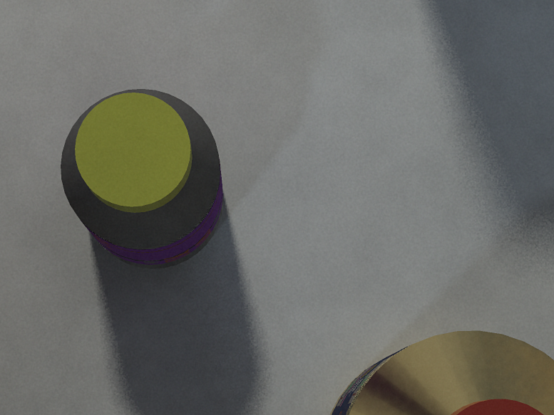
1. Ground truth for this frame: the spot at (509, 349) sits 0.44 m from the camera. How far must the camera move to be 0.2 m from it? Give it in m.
0.24 m
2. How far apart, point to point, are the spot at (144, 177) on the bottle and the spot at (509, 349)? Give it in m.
0.103 m
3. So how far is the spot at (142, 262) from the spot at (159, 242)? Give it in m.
0.051 m
